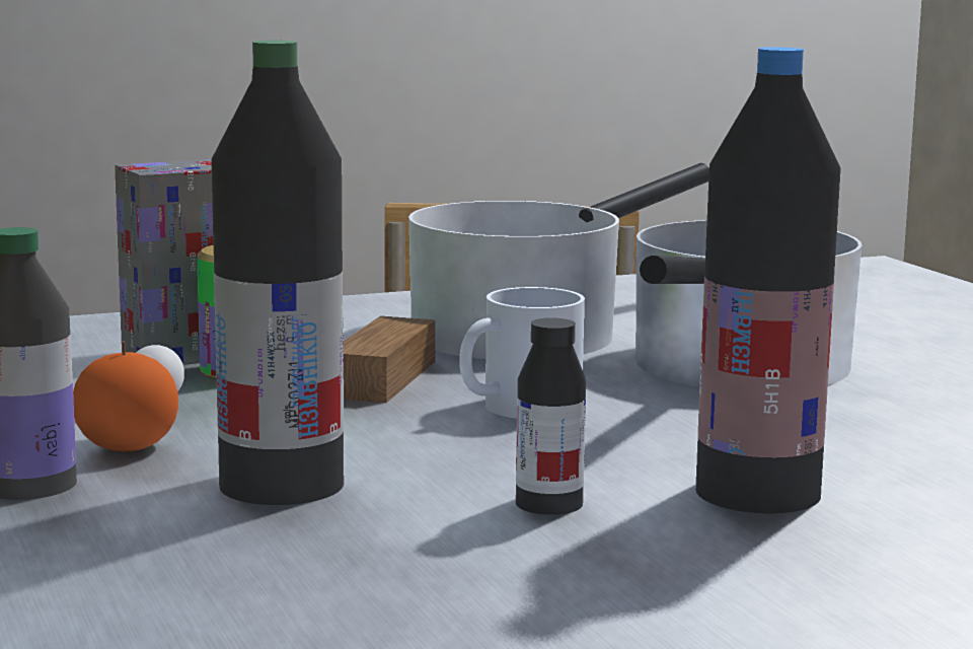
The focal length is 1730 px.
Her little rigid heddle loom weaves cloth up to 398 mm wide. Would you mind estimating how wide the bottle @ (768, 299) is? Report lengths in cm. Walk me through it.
Depth ≈ 117.2 cm
Edge pixels: (704, 276), (833, 283)
Size in pixels = √((833 - 704)² + (283 - 276)²) = 129 px
True size = depth × size in pixels / focal length = 117.2 × 129 / 1730 = 8.7 cm
